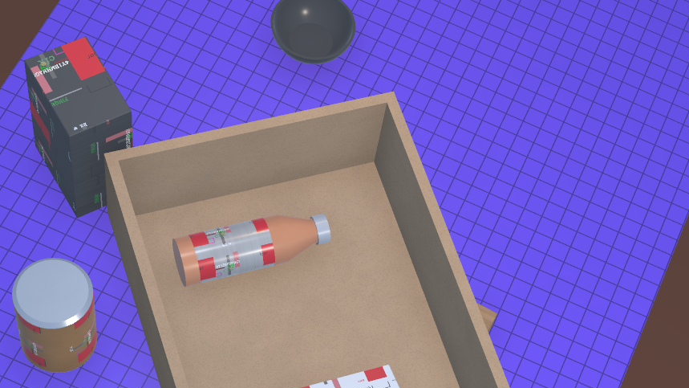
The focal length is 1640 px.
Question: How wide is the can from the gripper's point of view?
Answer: ~0.07 meters

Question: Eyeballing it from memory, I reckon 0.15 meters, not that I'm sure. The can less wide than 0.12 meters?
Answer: yep

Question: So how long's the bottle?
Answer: ~0.16 meters

